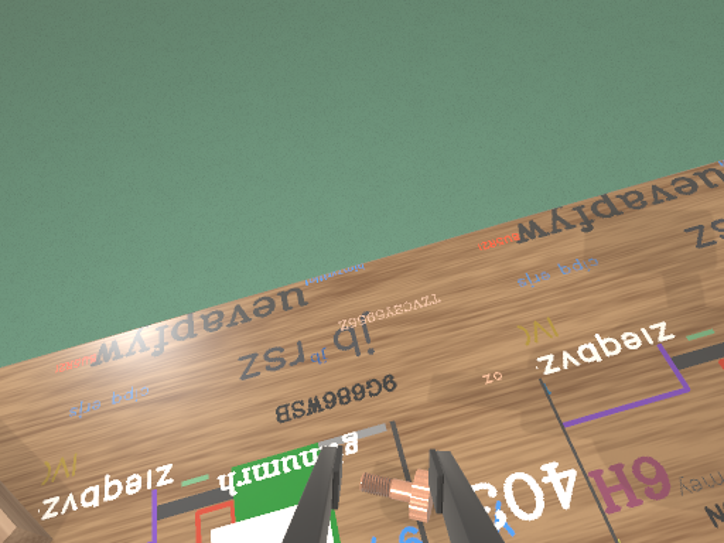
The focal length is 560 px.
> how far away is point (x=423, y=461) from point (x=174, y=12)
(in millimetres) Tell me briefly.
Straight-line distance, point (x=174, y=12) to point (x=423, y=461): 2309 millimeters.
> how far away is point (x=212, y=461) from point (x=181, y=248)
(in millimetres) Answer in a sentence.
The vector from point (x=181, y=248) to point (x=212, y=461) has a length of 1212 millimeters.
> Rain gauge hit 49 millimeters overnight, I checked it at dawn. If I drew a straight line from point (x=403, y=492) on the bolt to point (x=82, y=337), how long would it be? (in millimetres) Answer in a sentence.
A straight line from point (x=403, y=492) on the bolt to point (x=82, y=337) would be 1251 millimeters long.
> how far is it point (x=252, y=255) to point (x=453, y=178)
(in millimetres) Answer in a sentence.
The segment joining point (x=252, y=255) and point (x=453, y=178) has a length of 528 millimeters.
